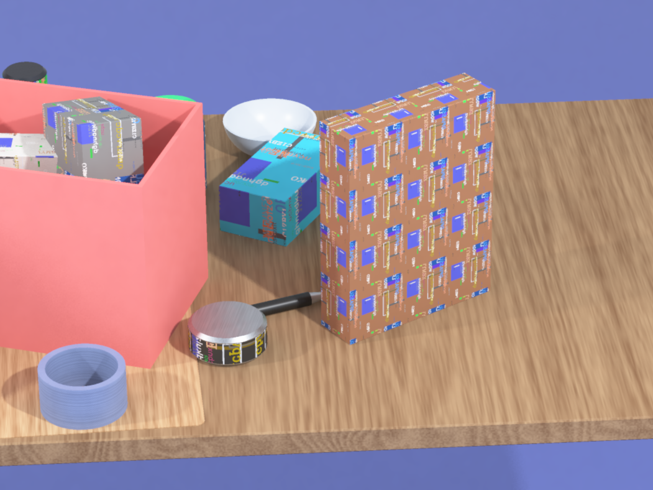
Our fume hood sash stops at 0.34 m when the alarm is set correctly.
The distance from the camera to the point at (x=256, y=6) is 5.78 m.
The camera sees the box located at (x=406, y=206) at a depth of 2.85 m.
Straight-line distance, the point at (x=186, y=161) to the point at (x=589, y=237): 0.51 m.
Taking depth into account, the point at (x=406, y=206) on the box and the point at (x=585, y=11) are 2.97 m apart.
